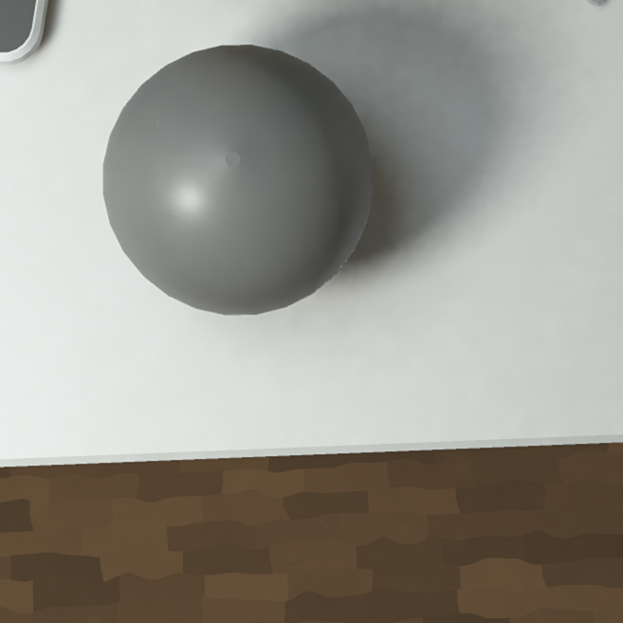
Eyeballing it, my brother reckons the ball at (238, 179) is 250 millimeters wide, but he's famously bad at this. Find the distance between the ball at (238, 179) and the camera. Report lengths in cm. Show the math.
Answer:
Actual span ≈ 6.5 cm
Edges: (103, 179), (373, 179)
Apparent span = 373 - 103 = 270 px
Focal length ≈ 1940 px
Depth = focal length × actual span / apparent span = 1940 × 6.5 / 270 = 46.7 cm
